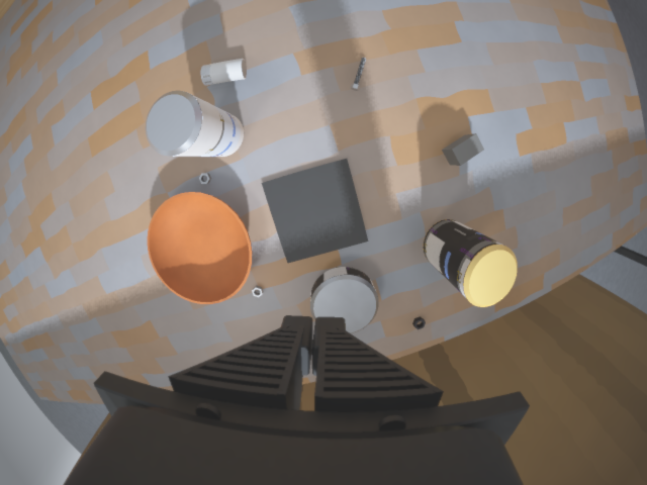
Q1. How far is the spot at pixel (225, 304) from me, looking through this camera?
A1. 37 cm

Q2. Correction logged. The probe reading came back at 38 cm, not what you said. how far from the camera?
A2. 38 cm

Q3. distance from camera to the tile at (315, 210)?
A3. 34 cm

